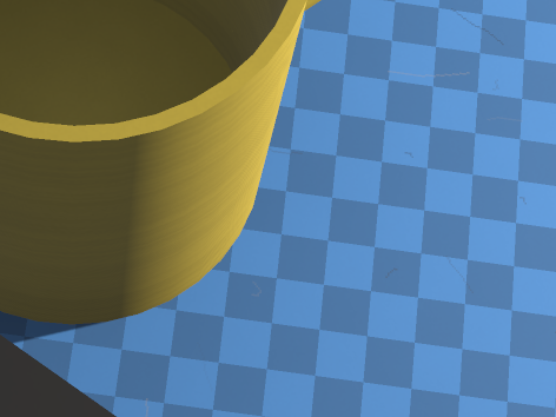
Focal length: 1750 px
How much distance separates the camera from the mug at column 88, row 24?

402 millimetres or so.

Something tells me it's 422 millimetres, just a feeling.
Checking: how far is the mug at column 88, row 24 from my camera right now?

That's 402 millimetres.

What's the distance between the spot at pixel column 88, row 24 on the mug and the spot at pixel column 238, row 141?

I'd say 92 millimetres.

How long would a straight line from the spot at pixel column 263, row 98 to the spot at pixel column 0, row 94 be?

About 97 millimetres apart.

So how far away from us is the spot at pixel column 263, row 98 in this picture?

It's roughly 316 millimetres from the lens.

